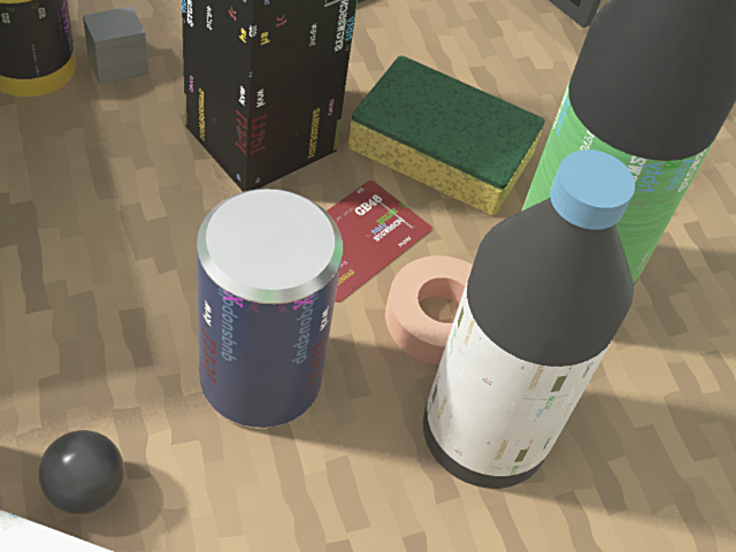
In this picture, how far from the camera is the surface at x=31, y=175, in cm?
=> 62.5 cm
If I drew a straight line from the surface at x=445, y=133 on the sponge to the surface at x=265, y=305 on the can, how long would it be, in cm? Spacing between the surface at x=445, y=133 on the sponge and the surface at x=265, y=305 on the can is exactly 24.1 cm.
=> 24.1 cm
